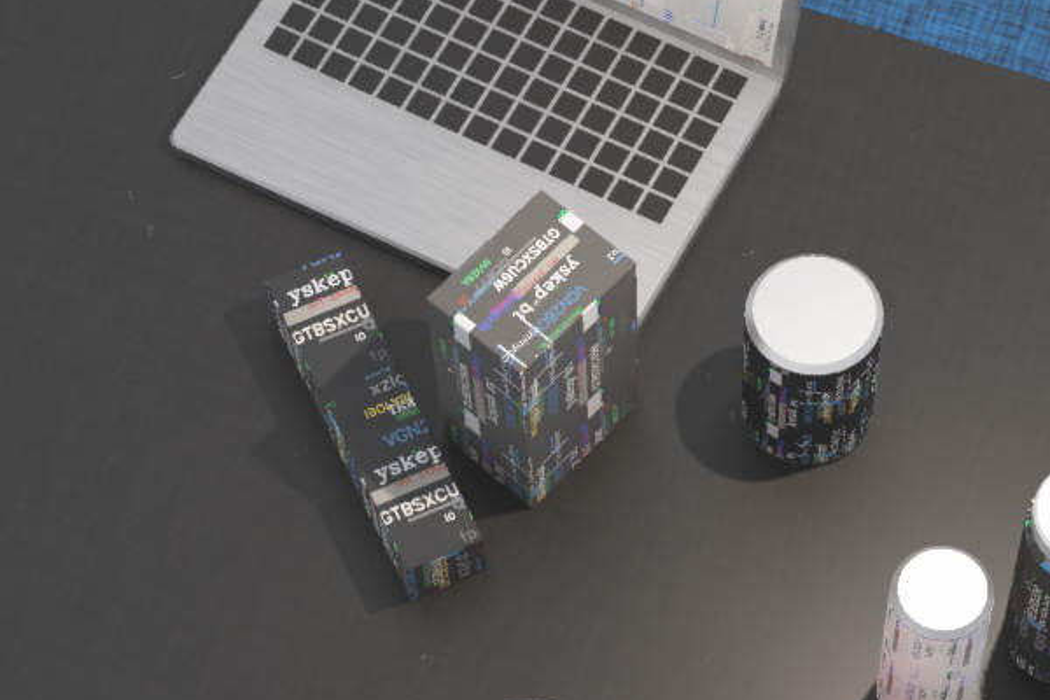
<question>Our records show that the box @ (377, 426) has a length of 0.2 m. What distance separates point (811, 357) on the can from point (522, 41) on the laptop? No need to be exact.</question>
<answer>0.3 m</answer>
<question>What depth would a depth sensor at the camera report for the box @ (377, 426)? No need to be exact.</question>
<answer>1.8 m</answer>
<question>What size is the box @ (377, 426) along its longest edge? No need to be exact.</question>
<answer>0.2 m</answer>
